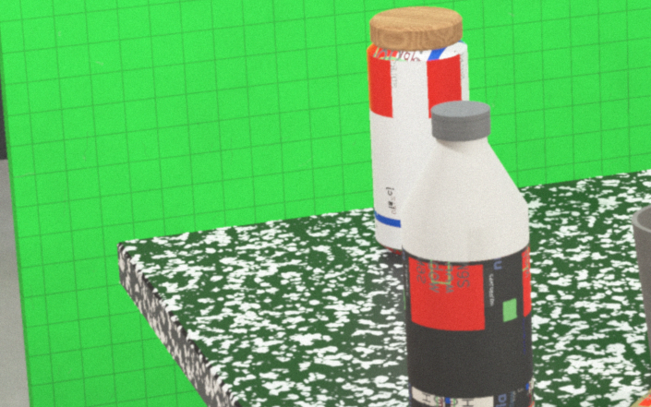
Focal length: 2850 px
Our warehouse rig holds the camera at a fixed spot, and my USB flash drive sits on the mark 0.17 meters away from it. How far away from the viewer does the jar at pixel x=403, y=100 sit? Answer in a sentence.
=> Relative to the camera, the jar at pixel x=403, y=100 sits at a depth of 1.73 meters.
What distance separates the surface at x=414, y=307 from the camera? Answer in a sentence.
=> The surface at x=414, y=307 has a depth from the camera of 1.46 meters.
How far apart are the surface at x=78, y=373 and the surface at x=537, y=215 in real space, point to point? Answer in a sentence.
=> Between the surface at x=78, y=373 and the surface at x=537, y=215, the distance is 0.51 meters.
